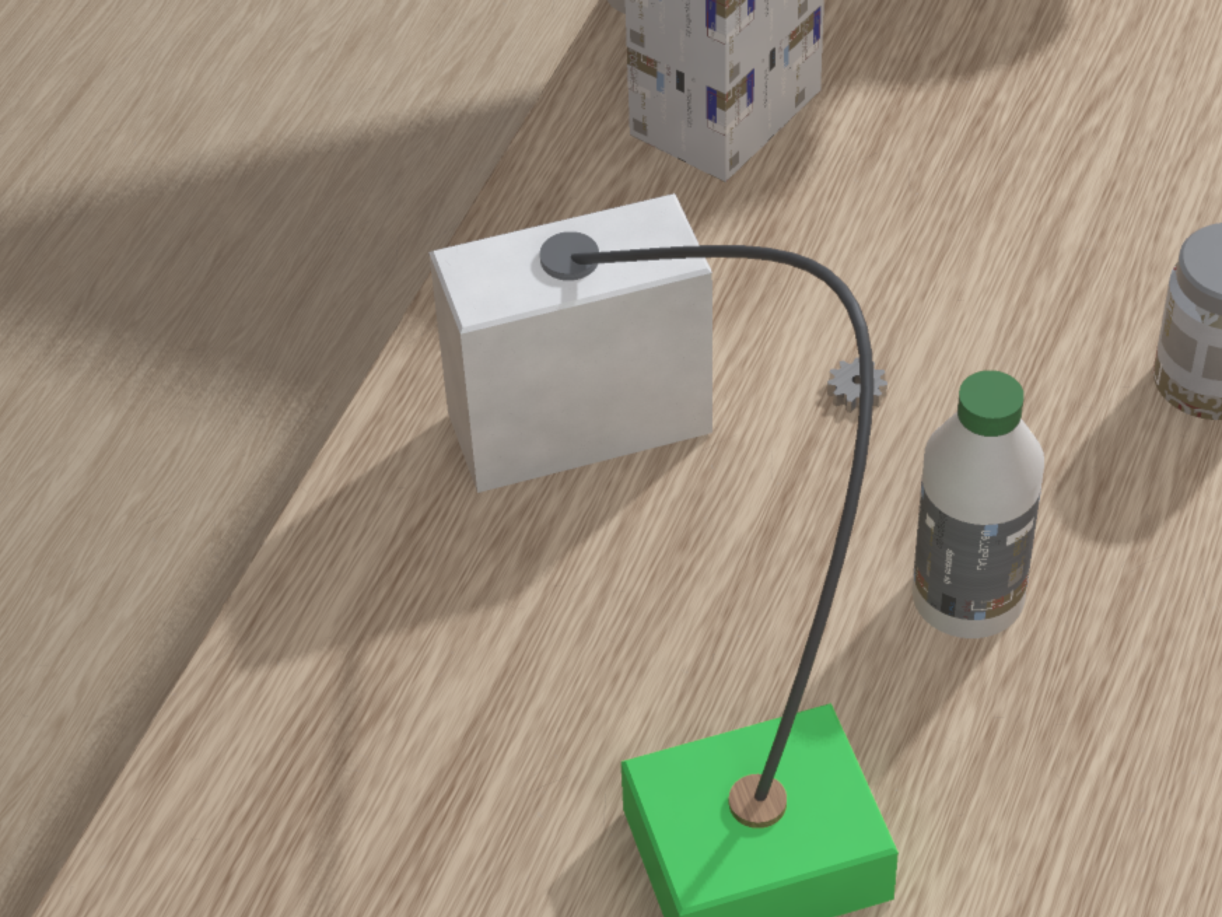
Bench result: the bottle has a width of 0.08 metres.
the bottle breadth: 0.08 metres.
